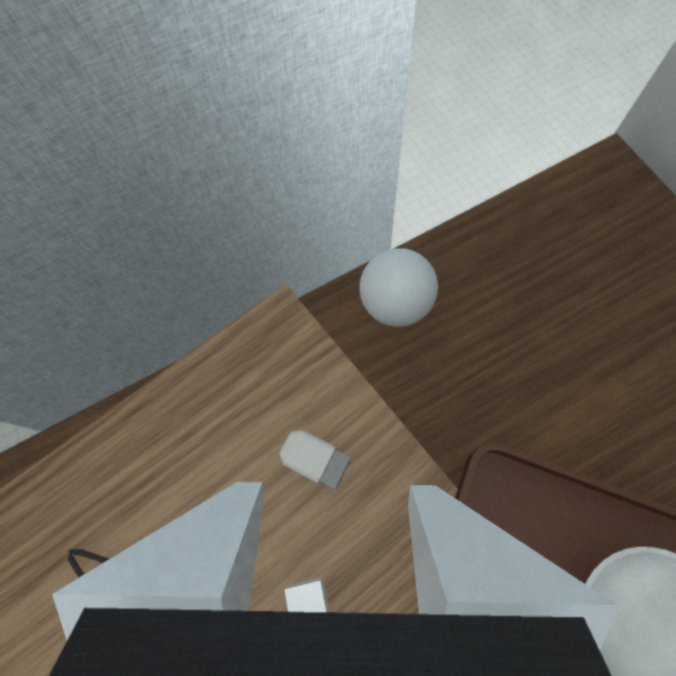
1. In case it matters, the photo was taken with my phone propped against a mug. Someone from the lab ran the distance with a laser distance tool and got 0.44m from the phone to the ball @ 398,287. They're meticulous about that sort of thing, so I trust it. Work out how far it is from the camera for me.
0.44m.
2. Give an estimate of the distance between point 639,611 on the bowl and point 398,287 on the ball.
Around 0.326m.
